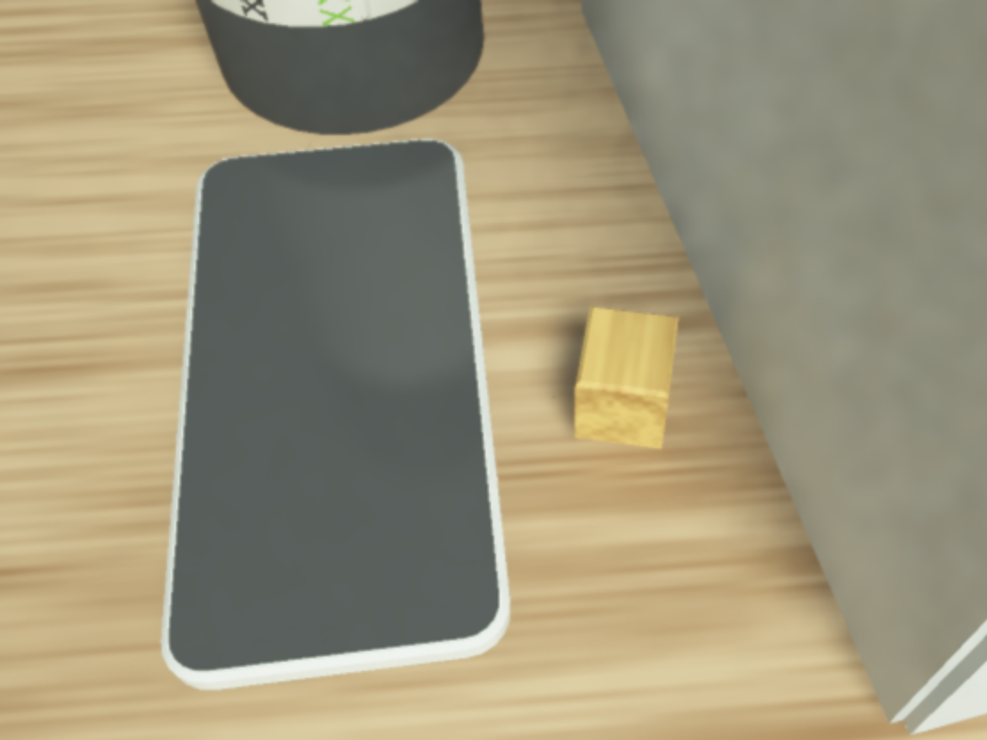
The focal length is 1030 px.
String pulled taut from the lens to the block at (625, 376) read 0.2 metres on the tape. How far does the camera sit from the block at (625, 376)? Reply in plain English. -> Measured from the camera, the block at (625, 376) is 0.2 metres away.
